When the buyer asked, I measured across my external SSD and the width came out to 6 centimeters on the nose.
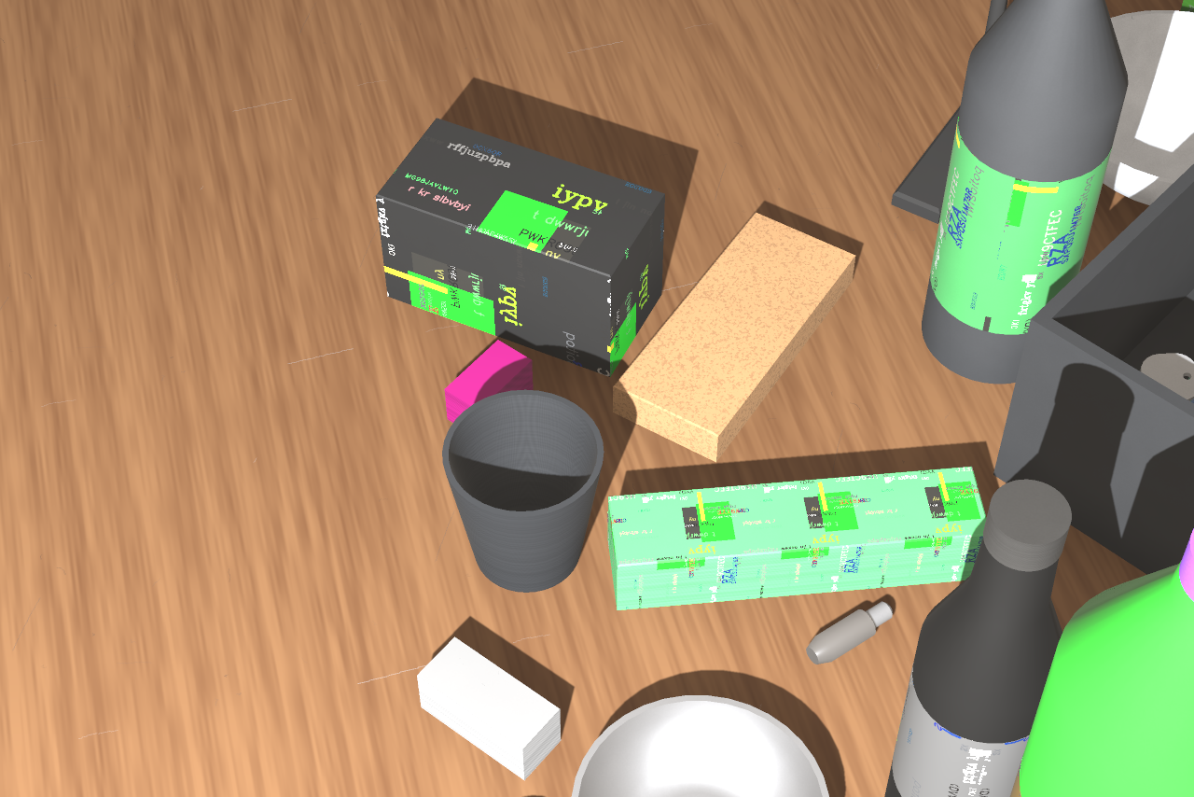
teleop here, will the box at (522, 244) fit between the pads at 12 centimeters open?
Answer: Yes.
